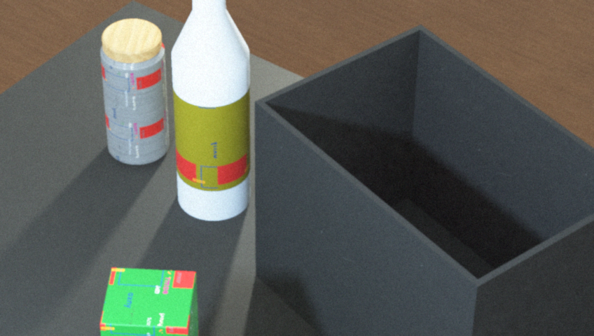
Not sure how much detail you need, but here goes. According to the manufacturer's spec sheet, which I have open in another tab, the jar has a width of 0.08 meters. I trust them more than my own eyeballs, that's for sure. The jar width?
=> 0.08 meters
